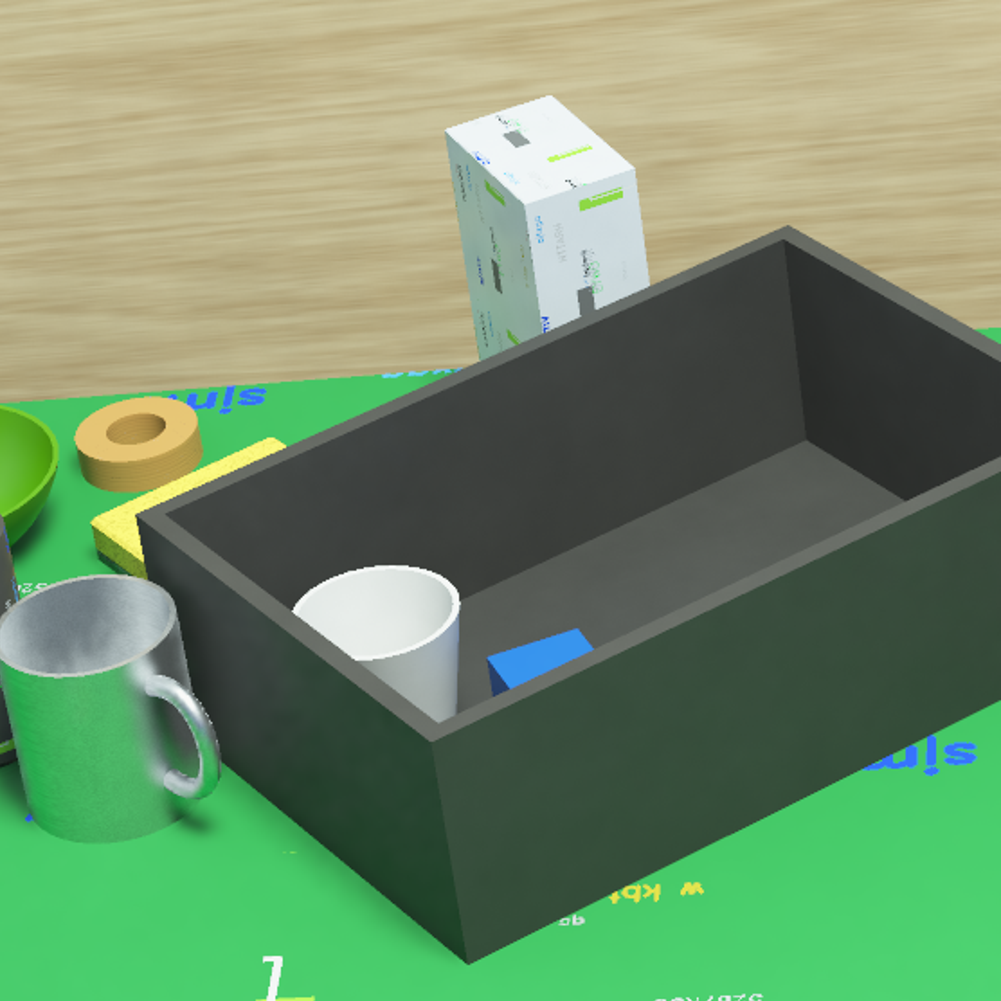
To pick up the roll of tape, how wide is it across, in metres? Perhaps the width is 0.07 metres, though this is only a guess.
0.06
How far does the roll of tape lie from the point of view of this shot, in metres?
2.59
